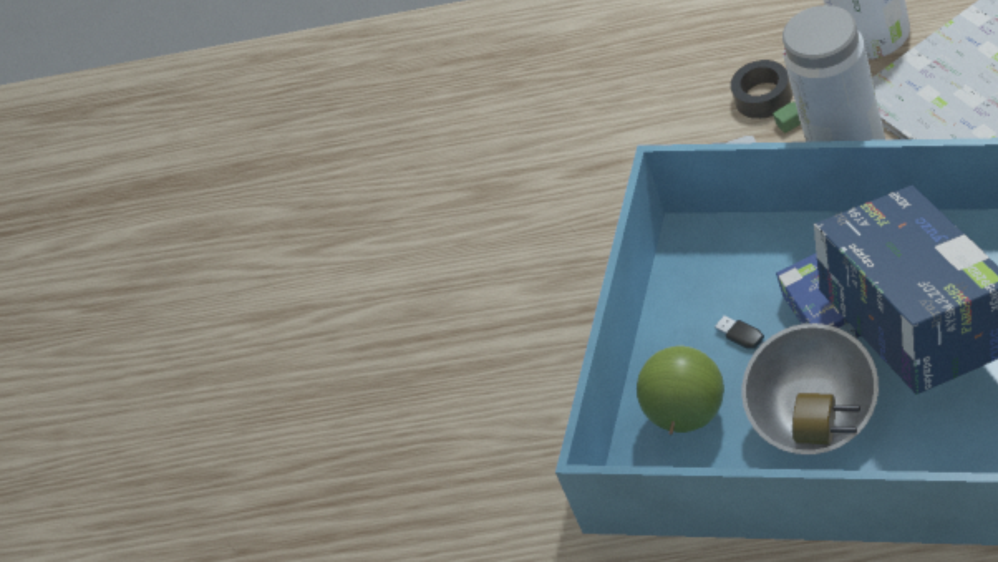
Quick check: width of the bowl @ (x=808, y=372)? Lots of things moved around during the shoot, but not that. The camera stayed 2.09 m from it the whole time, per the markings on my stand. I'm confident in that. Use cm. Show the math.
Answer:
Distance from the camera = 209.0 cm, as given
Edges: (743, 388), (877, 388)
Size in the image = 877 - 743 = 134 px
Focal length ≈ 2230 px
Physical size = distance from the camera · size in the image / focal length = 209.0 · 134 / 2230 = 12.6 cm
